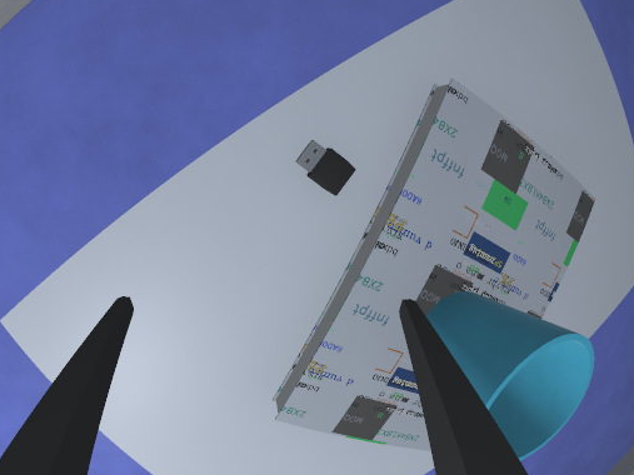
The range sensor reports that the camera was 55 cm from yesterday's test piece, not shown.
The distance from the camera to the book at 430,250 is 19.1 cm.
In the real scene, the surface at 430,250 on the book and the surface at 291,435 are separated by 15.3 cm, point to point.
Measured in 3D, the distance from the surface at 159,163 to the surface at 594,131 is 30 cm.
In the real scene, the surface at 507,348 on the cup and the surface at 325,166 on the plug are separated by 11.9 cm, point to point.
